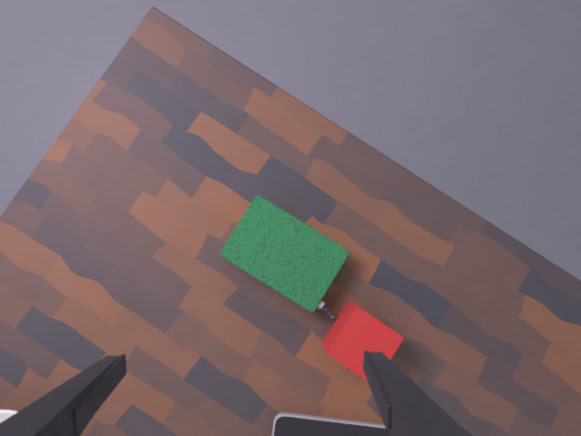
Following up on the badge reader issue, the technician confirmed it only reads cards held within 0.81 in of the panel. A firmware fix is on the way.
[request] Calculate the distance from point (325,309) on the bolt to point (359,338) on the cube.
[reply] I get 2.3 in.
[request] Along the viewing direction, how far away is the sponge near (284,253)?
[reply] Its depth is about 16.5 in.
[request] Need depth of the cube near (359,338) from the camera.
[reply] It's roughly 15.4 in from the lens.
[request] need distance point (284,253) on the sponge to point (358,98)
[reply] Somewhere around 33.2 in.
